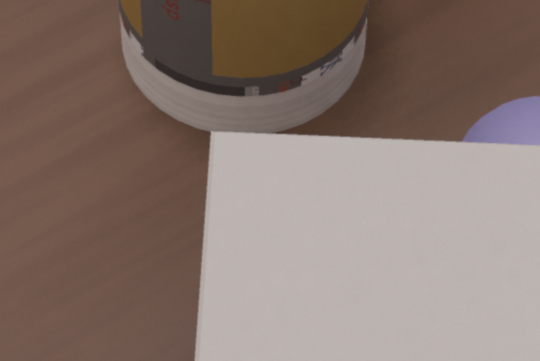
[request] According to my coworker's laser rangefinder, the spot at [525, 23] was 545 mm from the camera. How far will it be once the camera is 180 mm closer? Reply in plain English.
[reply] That comes to 365 mm.
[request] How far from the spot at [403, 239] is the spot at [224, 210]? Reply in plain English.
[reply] A straight line from the spot at [224, 210] to the spot at [403, 239] would be 35 mm long.
